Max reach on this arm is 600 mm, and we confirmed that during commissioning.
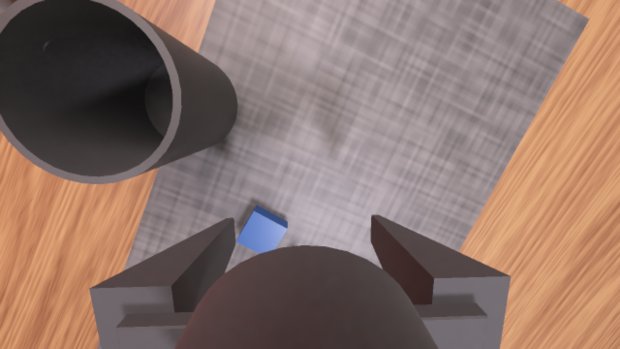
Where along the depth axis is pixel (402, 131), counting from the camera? Close to 221 mm.
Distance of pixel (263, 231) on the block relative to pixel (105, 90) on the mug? About 132 mm apart.
